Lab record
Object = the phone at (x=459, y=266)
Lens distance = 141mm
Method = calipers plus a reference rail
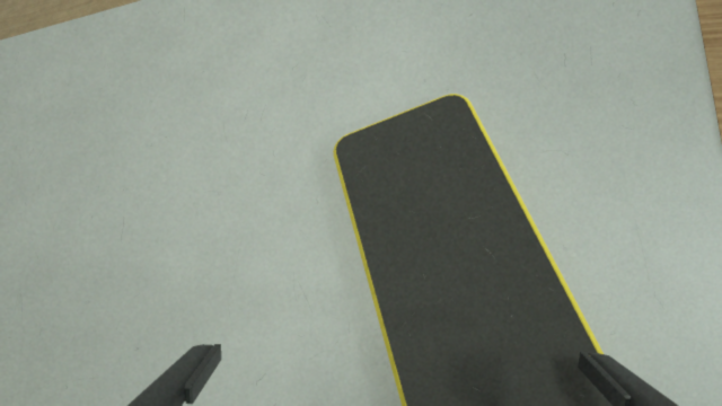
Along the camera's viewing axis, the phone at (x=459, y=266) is 141mm out.
